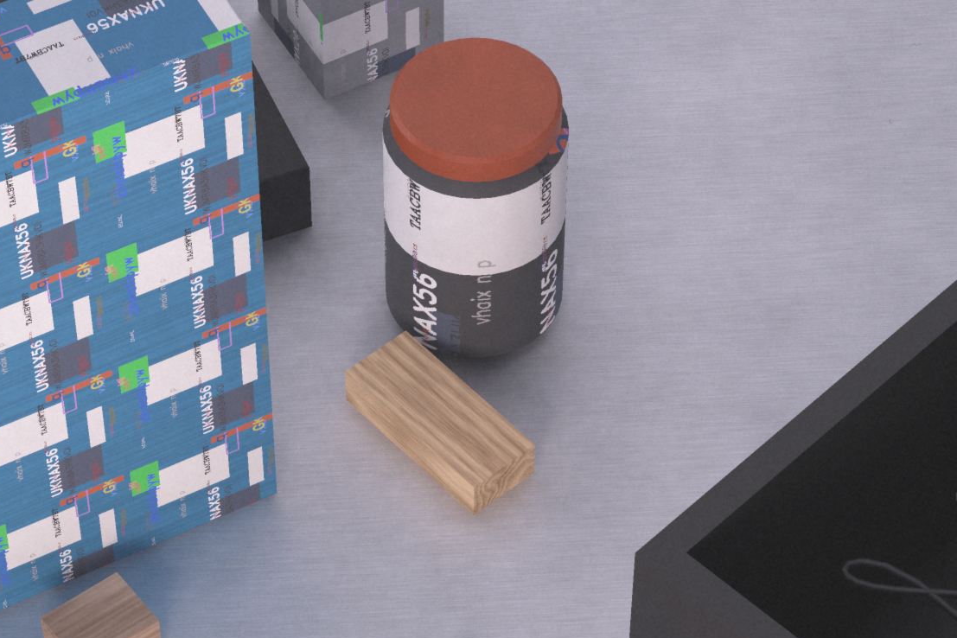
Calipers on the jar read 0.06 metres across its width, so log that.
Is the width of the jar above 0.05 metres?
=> yes
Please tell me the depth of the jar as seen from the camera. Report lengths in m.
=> approx. 1.19 metres
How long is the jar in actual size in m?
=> approx. 0.11 metres
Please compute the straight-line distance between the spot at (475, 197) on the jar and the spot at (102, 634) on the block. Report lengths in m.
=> approx. 0.18 metres
